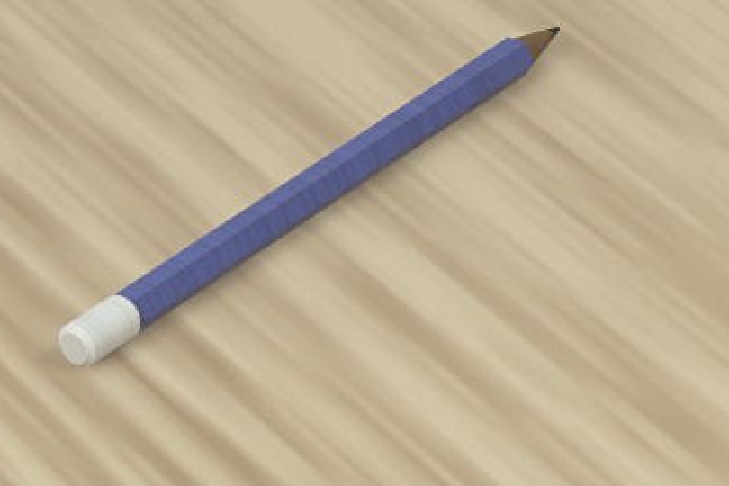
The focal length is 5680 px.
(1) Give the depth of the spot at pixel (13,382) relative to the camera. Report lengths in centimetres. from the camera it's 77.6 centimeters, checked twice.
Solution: 77.6 centimeters.
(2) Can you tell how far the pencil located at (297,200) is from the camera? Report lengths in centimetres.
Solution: Roughly 80.8 centimeters.
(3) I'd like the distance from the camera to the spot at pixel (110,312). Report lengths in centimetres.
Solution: Roughly 78 centimeters.
